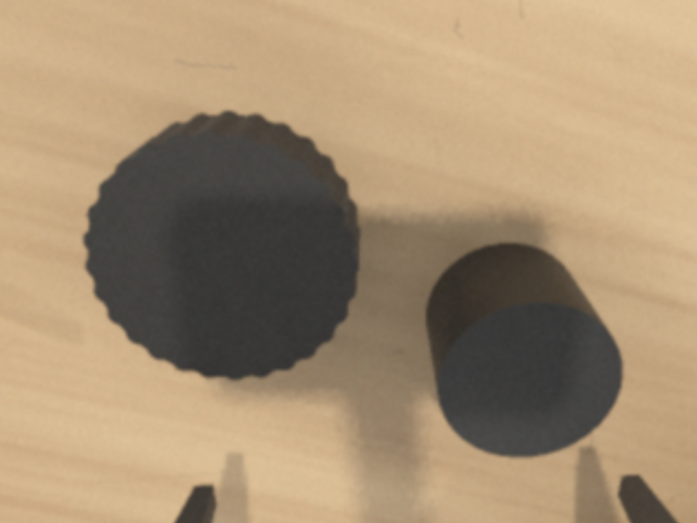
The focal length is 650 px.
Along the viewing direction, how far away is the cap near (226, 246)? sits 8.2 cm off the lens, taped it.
Depth: 8.2 cm.
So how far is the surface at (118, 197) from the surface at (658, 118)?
7.1 cm
